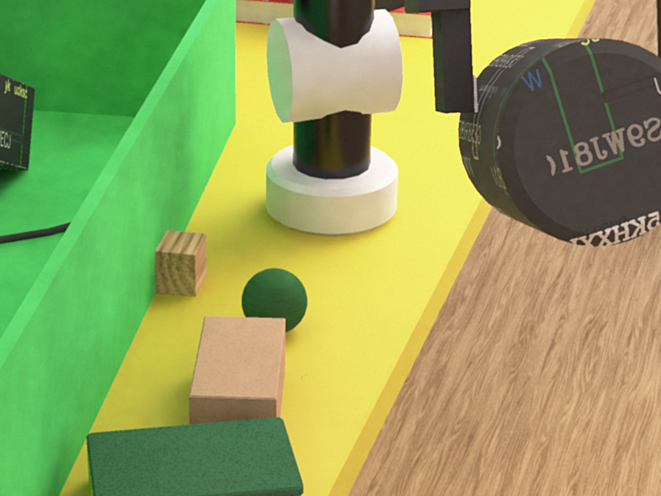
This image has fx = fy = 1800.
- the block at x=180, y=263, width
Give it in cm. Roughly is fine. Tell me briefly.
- About 3 cm across.
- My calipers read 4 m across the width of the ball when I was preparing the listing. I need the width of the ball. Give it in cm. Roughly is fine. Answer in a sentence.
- I think there's been a mix-up: it looks like 4 cm, not 4 m.
